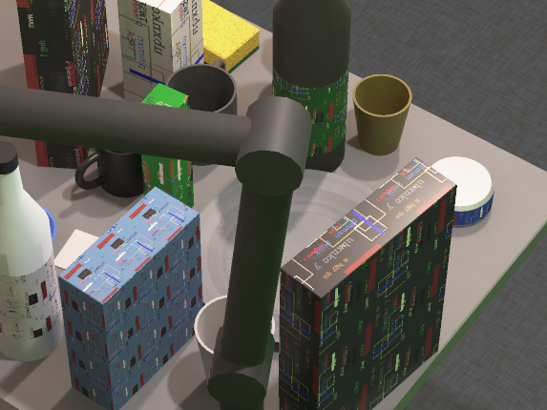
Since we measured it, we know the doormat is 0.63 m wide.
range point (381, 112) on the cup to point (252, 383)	0.59 m
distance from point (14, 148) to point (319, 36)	0.39 m
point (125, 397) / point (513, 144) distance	1.39 m
